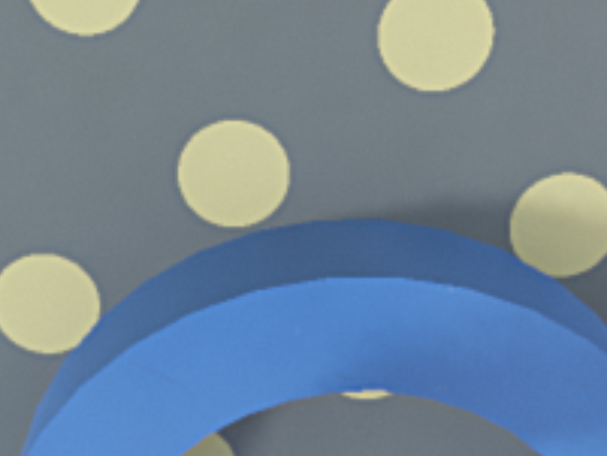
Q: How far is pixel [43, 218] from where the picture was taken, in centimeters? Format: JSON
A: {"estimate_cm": 19.1}
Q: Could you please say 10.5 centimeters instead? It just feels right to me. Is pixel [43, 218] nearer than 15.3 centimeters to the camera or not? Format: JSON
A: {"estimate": false}
